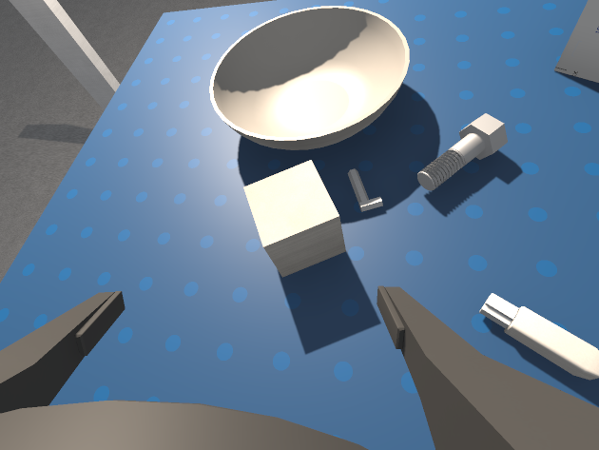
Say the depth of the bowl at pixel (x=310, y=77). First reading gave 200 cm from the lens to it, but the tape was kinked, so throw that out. Around 32.8 cm.
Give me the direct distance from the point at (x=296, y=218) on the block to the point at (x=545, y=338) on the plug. About 14.2 cm, straight-line.
